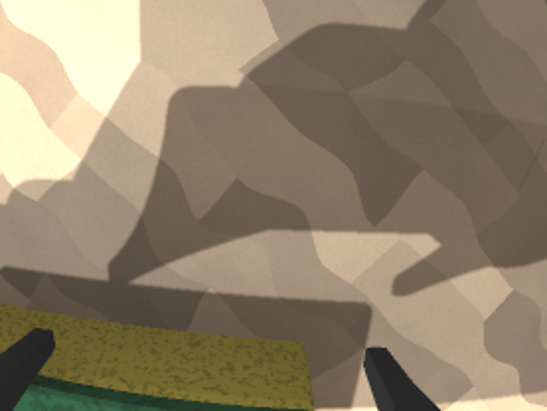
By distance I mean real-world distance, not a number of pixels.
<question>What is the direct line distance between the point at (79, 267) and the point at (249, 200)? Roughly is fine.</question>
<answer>Just about 5cm.</answer>
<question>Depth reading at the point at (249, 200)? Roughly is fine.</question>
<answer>The point at (249, 200) sits about 11cm away.</answer>
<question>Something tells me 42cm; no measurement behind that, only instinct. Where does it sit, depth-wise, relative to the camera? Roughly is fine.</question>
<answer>The point at (249, 200) sits about 11cm away.</answer>
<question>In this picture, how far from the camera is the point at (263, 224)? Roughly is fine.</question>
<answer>Around 11cm.</answer>
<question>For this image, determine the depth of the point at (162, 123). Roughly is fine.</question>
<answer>It's about 10cm away.</answer>
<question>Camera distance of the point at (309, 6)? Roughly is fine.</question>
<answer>10cm, roughly.</answer>
